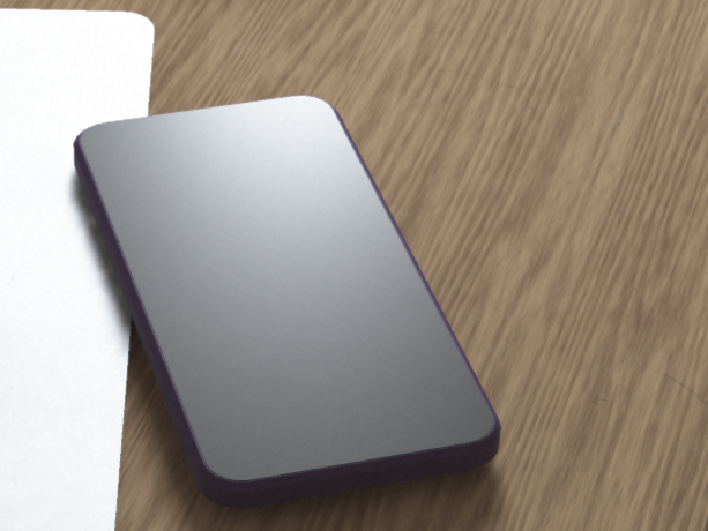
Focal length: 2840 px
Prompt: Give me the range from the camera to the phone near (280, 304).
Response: around 0.693 metres

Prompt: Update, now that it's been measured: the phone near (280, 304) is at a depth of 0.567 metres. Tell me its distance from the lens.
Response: 0.567 metres

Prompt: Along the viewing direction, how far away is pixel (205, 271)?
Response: around 0.574 metres

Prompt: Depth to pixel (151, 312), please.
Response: around 0.563 metres

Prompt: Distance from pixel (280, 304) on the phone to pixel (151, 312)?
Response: around 0.026 metres

